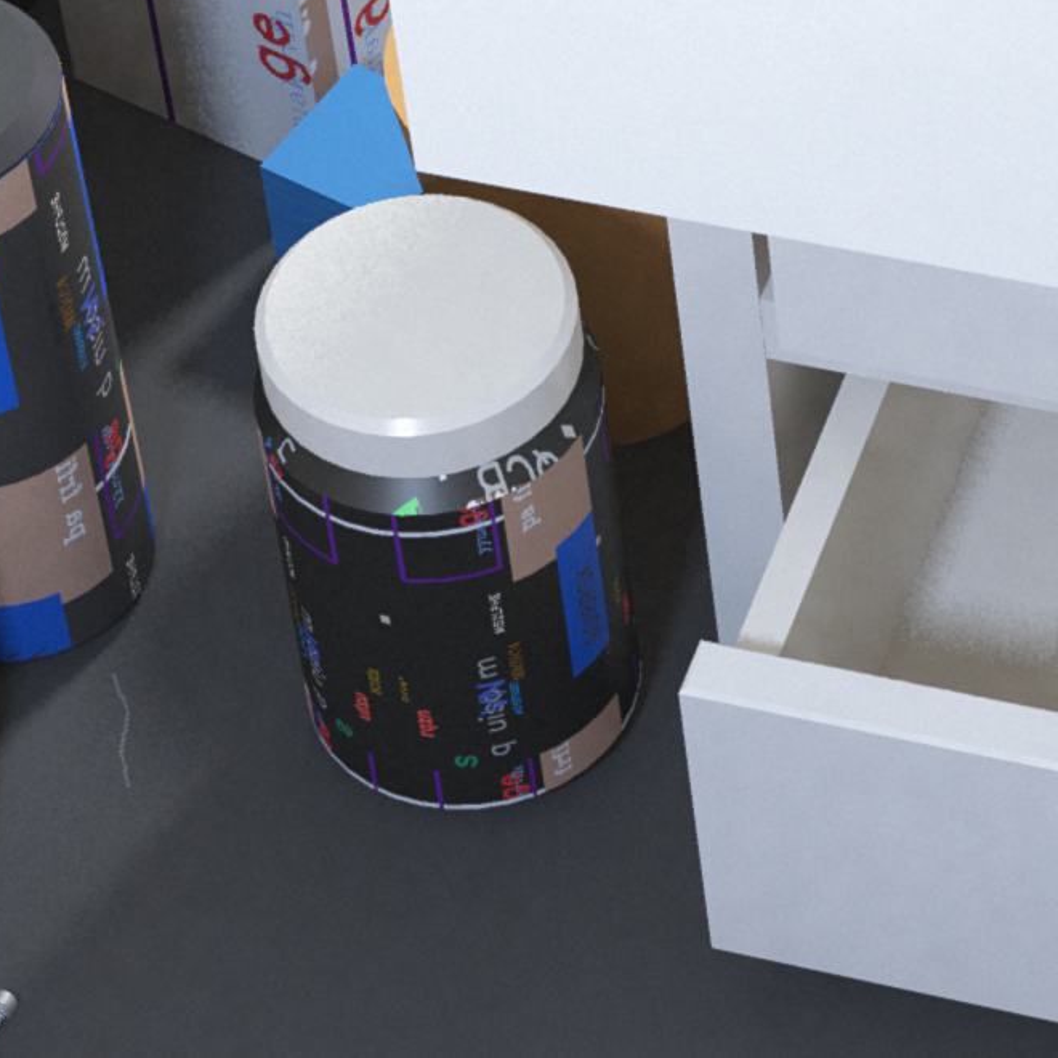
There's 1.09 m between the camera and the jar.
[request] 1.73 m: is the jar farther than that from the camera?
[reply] Nope
